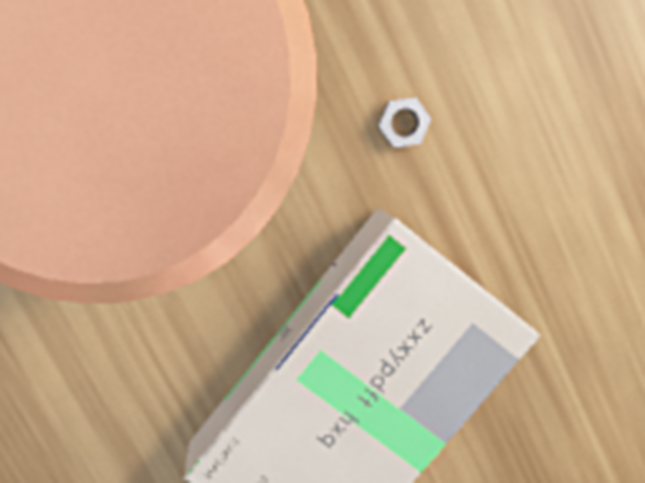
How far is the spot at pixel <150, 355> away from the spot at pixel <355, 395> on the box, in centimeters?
6.6
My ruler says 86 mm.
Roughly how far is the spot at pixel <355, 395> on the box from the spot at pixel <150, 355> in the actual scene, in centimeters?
8.6
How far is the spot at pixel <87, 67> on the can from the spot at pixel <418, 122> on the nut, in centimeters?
17.9
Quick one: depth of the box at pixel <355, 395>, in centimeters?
28.5
